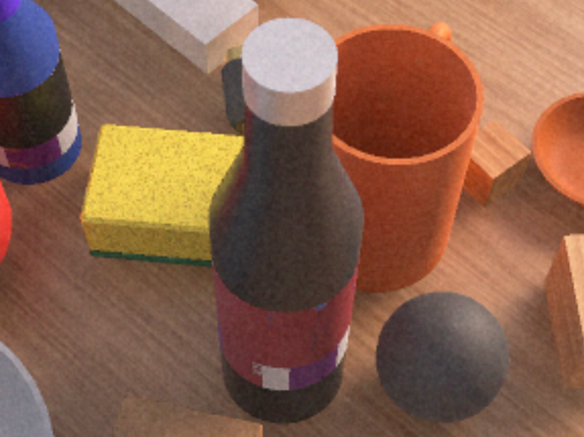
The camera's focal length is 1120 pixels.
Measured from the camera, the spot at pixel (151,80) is 646 mm away.
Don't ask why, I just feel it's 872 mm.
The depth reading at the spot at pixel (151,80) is 646 mm.
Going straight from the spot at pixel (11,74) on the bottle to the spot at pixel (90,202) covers 72 mm.
